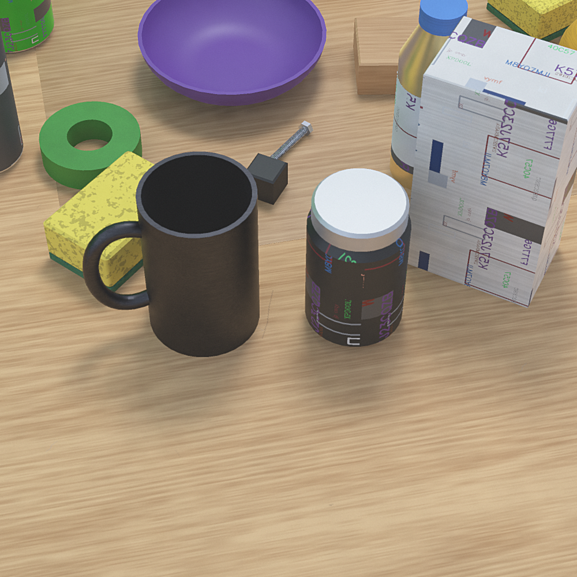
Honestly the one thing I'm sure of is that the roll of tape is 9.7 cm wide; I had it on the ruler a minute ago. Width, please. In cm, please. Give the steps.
Physical size = 9.7 cm, as given
There's nothing to calculate: the width is 9.7 cm.
